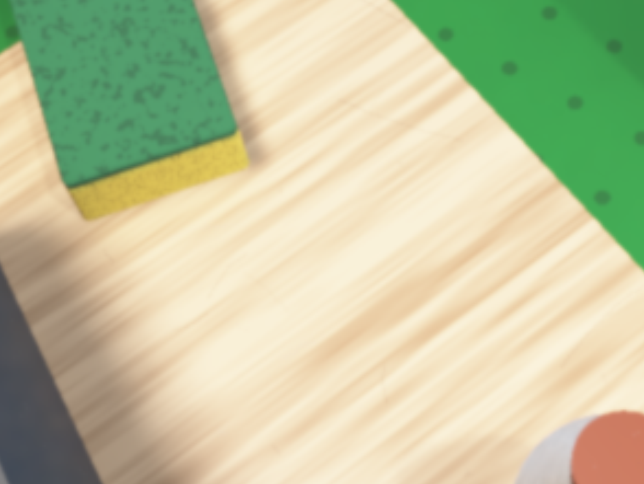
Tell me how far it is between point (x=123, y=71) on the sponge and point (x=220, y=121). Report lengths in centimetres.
Approximately 4.8 cm.

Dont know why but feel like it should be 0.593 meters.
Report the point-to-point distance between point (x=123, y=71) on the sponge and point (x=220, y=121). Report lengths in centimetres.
Approximately 4.8 cm.

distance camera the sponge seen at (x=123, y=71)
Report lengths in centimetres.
Approximately 67.3 cm.

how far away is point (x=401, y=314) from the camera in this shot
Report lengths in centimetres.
Approximately 65.2 cm.

